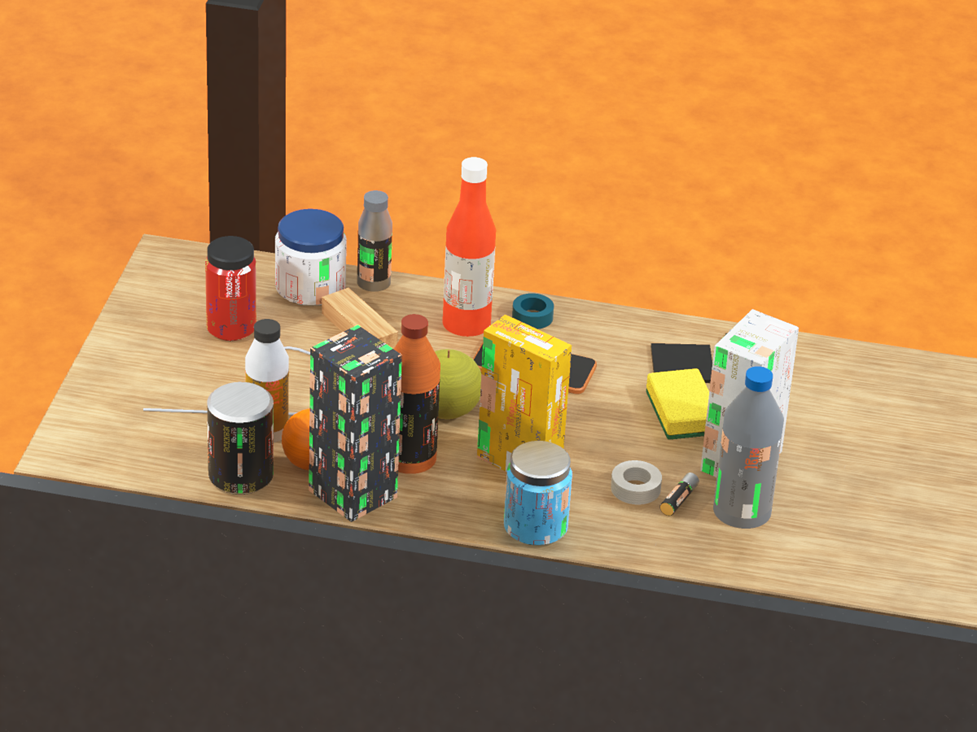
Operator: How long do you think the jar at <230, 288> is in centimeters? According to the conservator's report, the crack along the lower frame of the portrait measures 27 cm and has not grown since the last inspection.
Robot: Somewhere around 13 cm.
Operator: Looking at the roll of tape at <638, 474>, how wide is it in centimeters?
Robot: Probably around 6 cm.
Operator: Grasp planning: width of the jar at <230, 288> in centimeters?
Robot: I'd put it at 6 cm.
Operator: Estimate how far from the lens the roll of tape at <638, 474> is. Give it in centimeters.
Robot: I'd estimate 321 cm.
